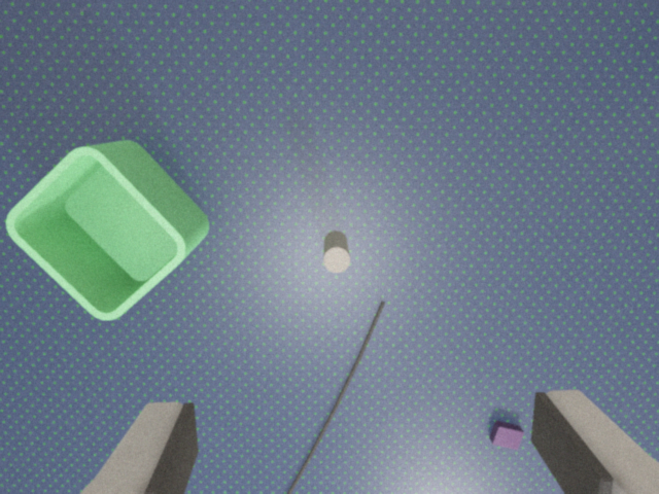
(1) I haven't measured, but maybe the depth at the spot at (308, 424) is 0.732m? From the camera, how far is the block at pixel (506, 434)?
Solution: 0.522m
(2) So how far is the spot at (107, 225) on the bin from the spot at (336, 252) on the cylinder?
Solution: 0.213m
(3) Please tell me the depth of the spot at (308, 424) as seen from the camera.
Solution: 0.532m
